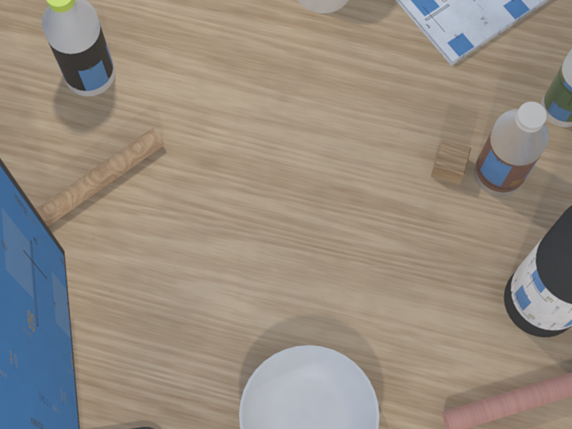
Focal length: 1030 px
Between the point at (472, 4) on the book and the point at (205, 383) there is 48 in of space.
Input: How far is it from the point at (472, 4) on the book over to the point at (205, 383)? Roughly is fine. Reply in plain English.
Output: Straight line: 48 in.
